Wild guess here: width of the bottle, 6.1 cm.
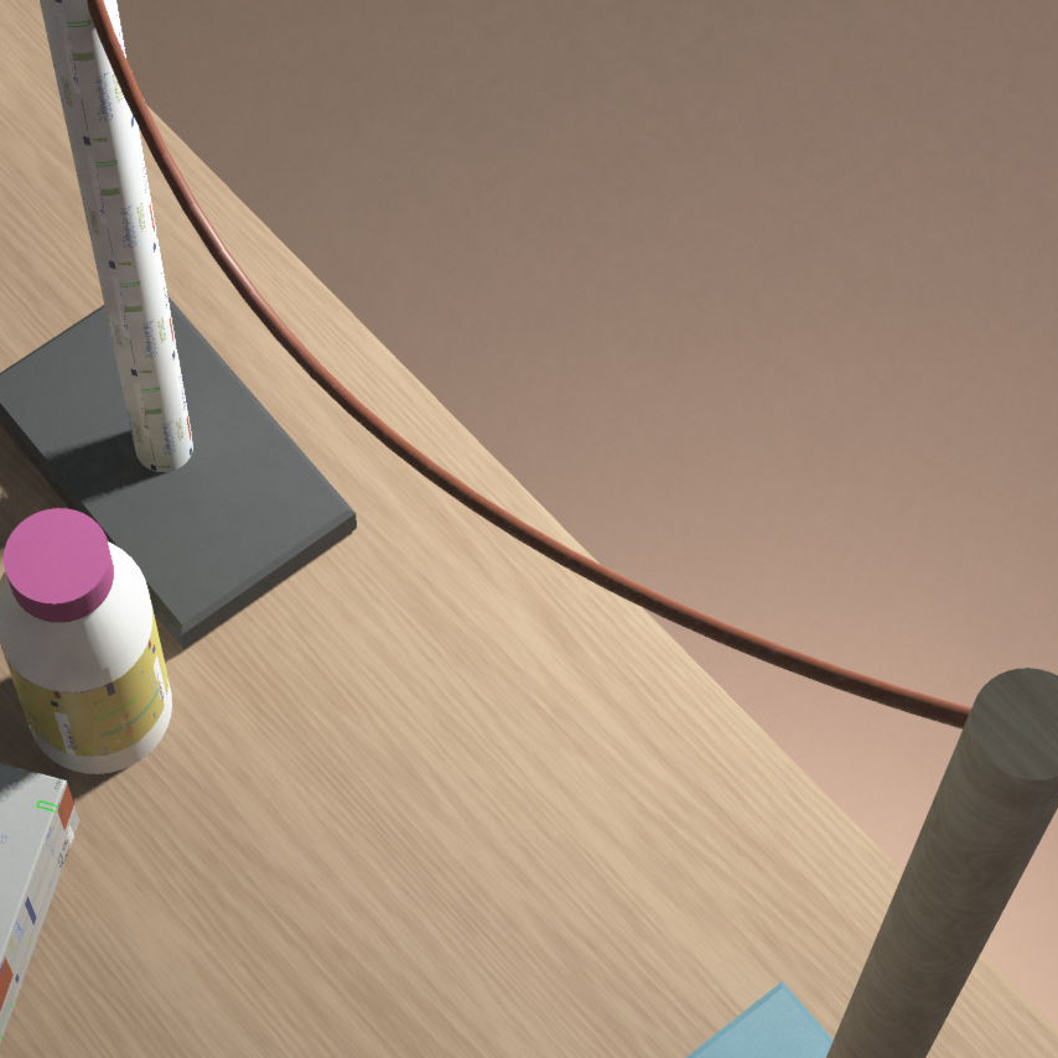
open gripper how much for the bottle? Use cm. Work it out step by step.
Distance ≈ 84.5 cm
Edges: (5, 659), (155, 621)
Size in the image = √((155 − 5)² + (659 − 621)²) = 155 px
Focal length ≈ 2890 px
Real size = distance × size in the image ÷ focal length = 84.5 × 155 ÷ 2890 = 4.5 cm
